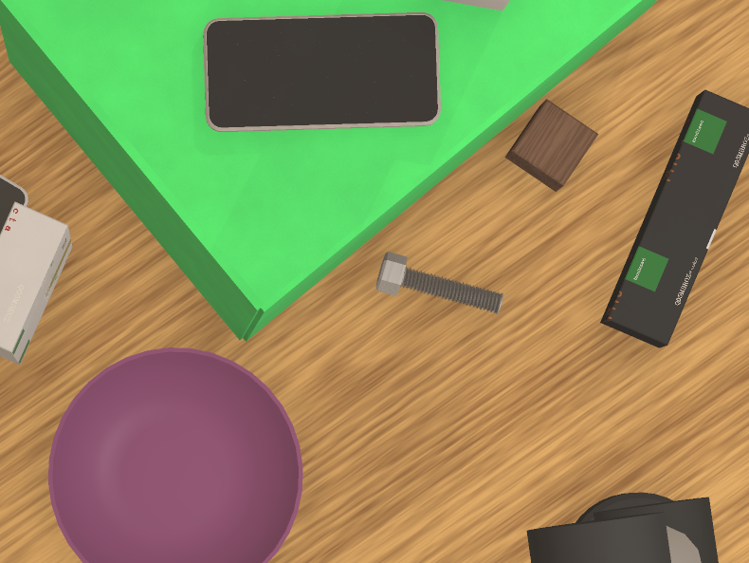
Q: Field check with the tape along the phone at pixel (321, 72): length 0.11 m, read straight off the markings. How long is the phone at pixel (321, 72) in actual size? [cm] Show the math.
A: True size ≈ 11.0 cm (given)
No estimate is needed, so the answer is 11.0 cm.
